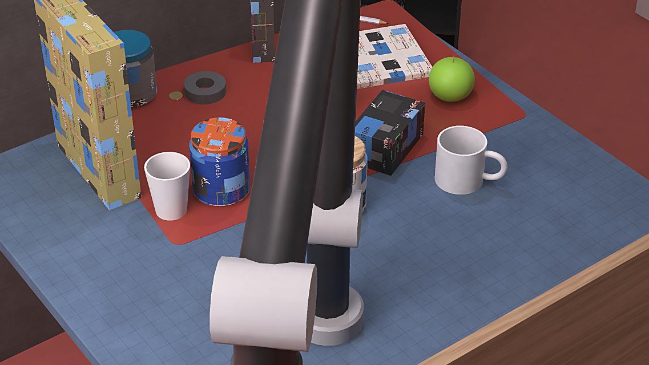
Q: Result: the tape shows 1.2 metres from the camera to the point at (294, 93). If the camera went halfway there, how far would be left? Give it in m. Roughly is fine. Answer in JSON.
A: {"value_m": 0.6}
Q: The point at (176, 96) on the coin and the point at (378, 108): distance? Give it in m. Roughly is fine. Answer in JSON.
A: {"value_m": 0.37}
